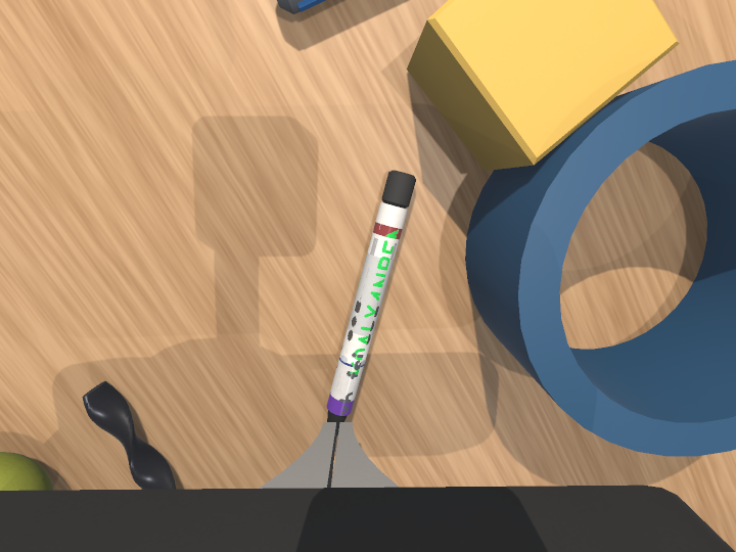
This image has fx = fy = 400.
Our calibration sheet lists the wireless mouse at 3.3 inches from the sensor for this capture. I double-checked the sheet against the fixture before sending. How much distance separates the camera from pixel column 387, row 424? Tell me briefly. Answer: It's roughly 6.1 inches from the lens.
